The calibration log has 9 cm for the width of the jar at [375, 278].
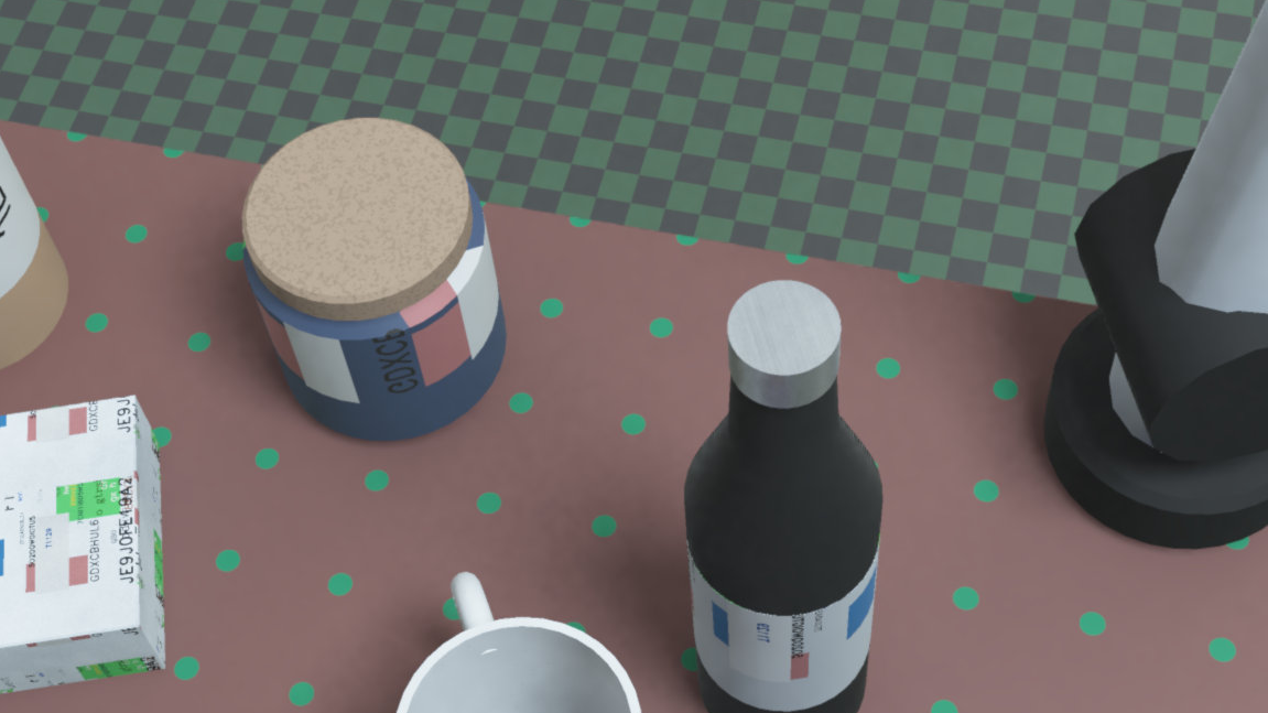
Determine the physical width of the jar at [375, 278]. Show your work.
Physical span ≈ 9.0 cm (given)
So the width is 9.0 cm.
